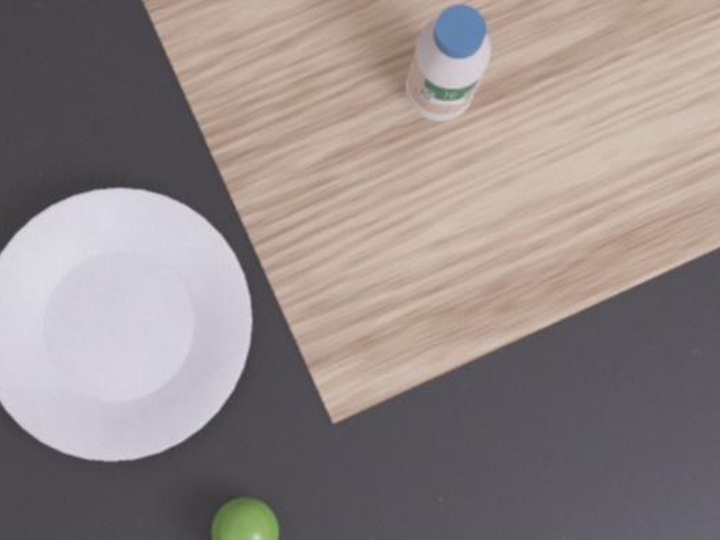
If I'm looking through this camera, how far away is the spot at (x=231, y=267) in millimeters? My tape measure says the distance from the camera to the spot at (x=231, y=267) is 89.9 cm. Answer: 899 mm
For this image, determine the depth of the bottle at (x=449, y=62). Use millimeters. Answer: 849 mm
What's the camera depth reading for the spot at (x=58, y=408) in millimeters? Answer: 886 mm
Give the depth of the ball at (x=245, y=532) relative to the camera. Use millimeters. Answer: 851 mm
